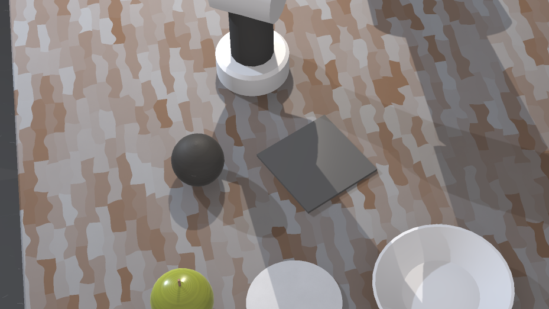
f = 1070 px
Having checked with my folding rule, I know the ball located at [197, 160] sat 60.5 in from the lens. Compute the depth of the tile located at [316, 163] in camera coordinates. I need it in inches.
That's 63.4 in.
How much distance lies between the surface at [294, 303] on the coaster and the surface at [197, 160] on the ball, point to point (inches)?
I get 9.8 in.
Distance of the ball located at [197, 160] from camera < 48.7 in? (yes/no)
No
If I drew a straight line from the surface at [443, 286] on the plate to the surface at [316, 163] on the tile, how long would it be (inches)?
It comes to 10.8 in.
